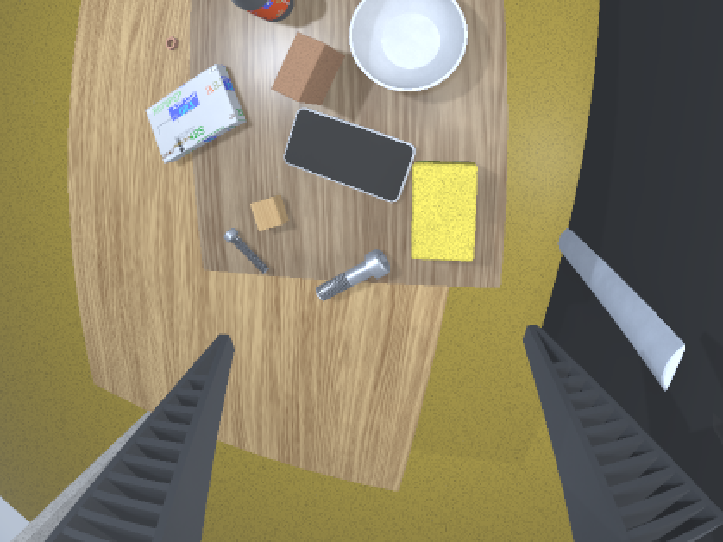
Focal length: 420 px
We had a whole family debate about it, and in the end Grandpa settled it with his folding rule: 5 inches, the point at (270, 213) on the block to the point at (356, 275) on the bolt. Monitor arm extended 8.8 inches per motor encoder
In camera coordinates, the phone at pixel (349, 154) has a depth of 18 inches.
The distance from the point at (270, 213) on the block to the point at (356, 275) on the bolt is 5 inches.
